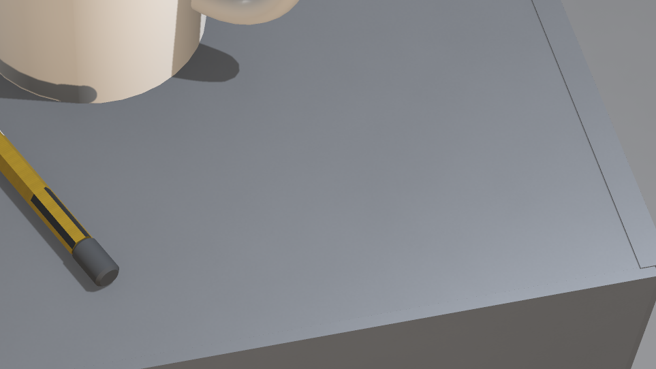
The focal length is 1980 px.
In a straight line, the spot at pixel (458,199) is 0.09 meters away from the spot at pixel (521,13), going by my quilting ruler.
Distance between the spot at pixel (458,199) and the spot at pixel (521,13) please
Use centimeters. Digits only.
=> 9
